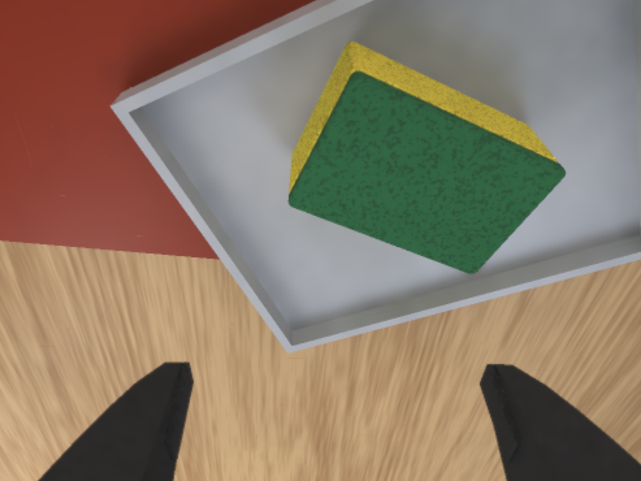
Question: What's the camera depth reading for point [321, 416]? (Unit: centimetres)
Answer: It's 35.1cm away.

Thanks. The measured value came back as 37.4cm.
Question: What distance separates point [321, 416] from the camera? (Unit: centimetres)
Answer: No need to estimate: it's 37.4cm.

